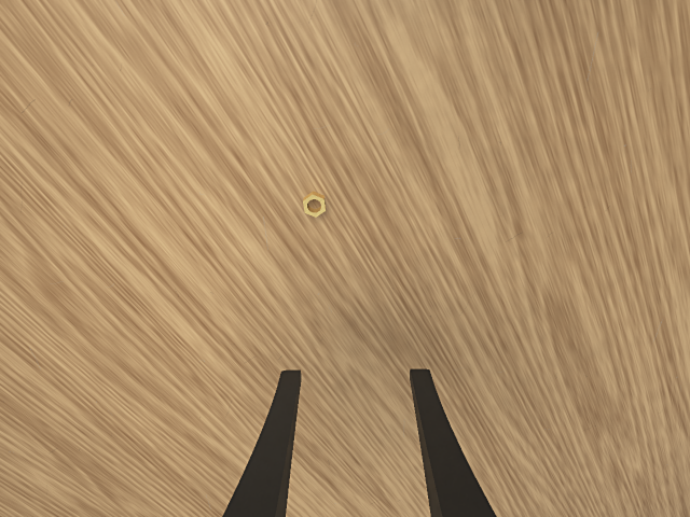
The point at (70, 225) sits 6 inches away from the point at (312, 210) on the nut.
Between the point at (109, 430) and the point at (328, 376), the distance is 8 inches.
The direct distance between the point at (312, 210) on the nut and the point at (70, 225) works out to 6 inches.
